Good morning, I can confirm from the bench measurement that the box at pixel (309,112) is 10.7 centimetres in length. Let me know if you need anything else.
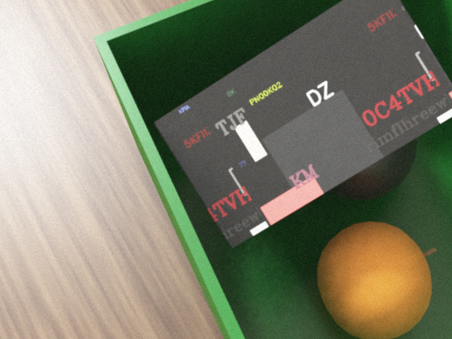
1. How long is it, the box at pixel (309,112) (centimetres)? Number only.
10.7
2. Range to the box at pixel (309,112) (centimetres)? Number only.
27.4
